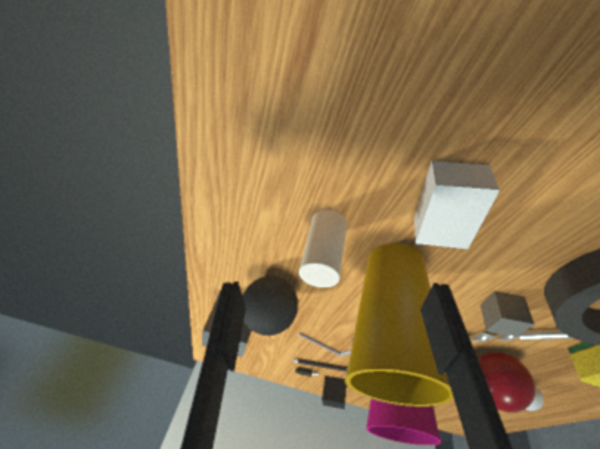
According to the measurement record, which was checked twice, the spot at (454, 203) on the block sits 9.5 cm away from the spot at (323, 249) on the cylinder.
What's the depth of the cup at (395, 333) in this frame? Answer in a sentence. Along the camera's viewing axis, the cup at (395, 333) is 20.5 cm out.
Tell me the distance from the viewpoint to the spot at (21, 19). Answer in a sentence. The distance between the lens and the spot at (21, 19) is 127.8 cm.
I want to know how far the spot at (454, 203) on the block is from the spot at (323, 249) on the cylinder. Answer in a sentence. From the spot at (454, 203) on the block to the spot at (323, 249) on the cylinder it is 9.5 cm.
